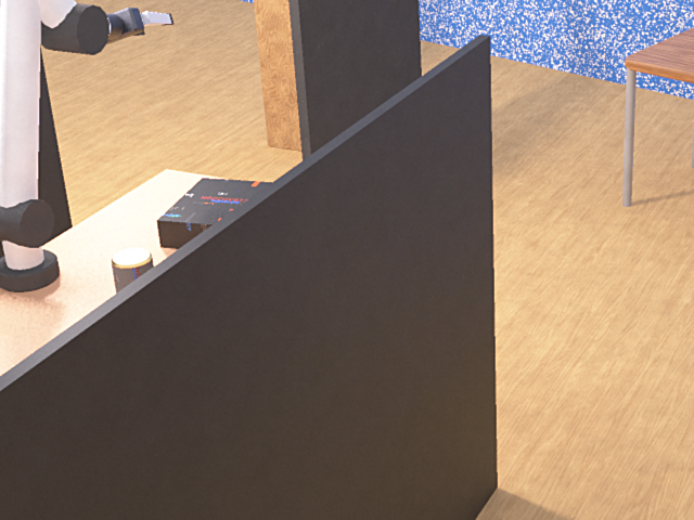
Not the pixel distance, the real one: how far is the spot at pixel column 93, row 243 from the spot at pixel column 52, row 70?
The Euclidean distance from the spot at pixel column 93, row 243 to the spot at pixel column 52, row 70 measures 3.29 m.
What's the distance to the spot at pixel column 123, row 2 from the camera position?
The distance from the camera to the spot at pixel column 123, row 2 is 6.46 m.
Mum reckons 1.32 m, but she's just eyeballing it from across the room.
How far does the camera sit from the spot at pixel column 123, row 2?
The distance from the camera to the spot at pixel column 123, row 2 is 6.46 m.
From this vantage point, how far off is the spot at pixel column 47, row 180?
Along the camera's viewing axis, the spot at pixel column 47, row 180 is 2.82 m out.
